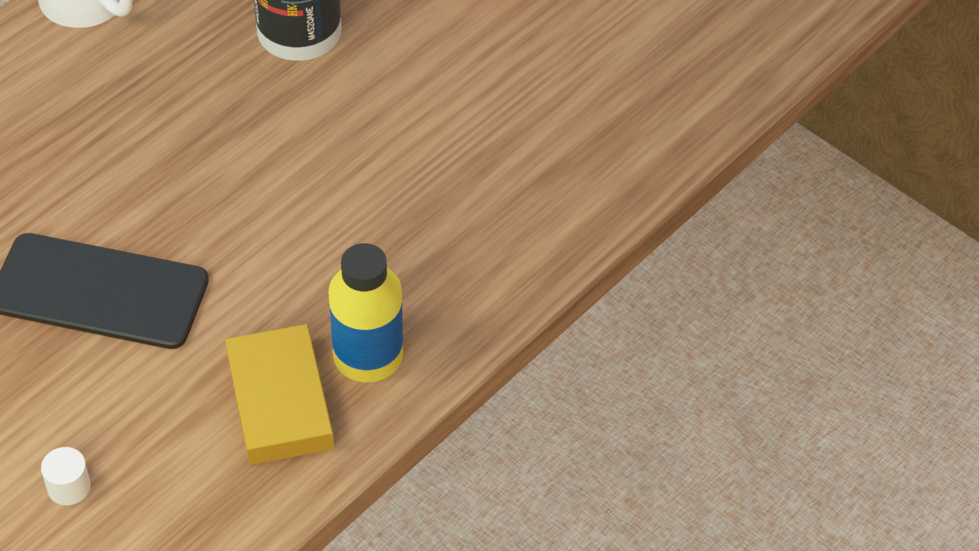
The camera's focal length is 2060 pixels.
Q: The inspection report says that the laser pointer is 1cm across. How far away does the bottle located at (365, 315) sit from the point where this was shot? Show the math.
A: Real size ≈ 4.8 cm
Edge pixels: (330, 313), (402, 312)
Size in pixels = √((402 - 330)² + (313 - 312)²) = 72 px
Depth = focal length × real size / size in pixels = 2060 × 4.8 / 72 = 137.3 cm
